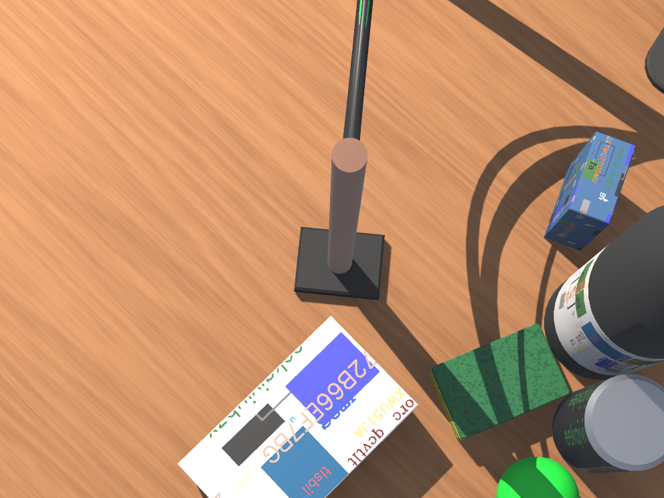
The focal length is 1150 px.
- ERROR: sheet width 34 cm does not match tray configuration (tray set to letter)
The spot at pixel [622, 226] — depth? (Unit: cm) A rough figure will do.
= 95
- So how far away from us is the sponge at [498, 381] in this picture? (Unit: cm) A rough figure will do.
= 89
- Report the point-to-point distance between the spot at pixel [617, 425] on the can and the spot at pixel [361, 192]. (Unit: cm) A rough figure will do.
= 26
